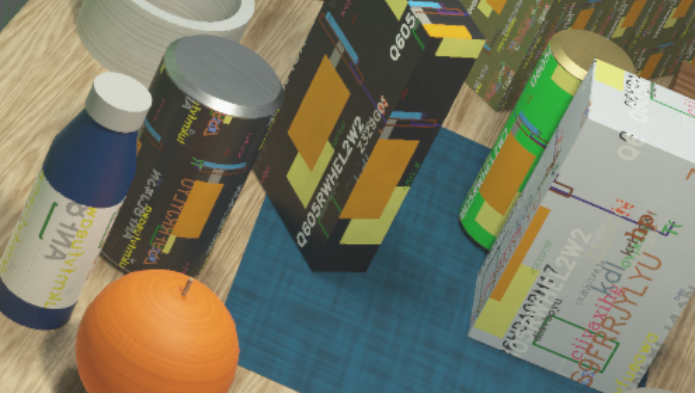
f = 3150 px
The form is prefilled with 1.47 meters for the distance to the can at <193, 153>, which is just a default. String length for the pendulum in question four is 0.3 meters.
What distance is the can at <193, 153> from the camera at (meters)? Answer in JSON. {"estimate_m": 1.6}
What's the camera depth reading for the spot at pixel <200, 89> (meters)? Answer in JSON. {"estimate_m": 1.59}
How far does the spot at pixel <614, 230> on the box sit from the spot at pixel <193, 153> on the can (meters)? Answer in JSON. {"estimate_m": 0.24}
